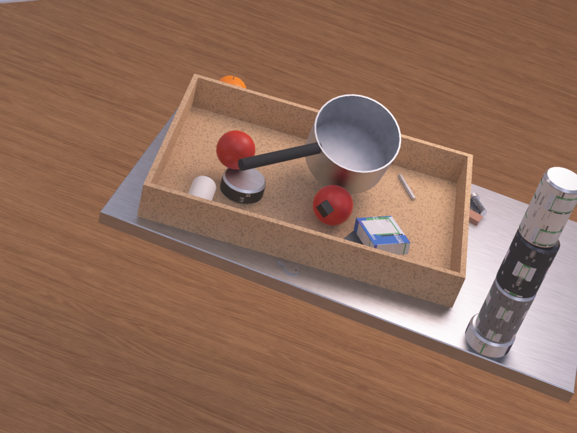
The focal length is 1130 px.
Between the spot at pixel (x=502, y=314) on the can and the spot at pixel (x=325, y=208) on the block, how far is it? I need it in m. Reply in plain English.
The straight-line distance between the spot at pixel (x=325, y=208) on the block and the spot at pixel (x=502, y=314) on the can is 0.39 metres.

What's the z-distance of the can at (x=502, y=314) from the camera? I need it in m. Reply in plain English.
The scene depth at the can at (x=502, y=314) is 1.92 metres.

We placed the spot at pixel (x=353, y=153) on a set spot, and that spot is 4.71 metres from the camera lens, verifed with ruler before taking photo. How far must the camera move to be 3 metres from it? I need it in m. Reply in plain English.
It works out to 1.71 metres.

